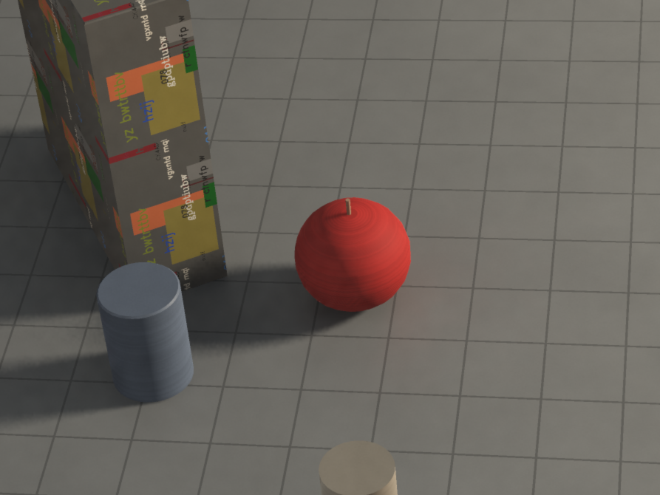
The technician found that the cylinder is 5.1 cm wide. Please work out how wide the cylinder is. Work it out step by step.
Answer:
True size ~ 5.1 cm (from the question)
No estimate is needed, so the answer is 5.1 cm.
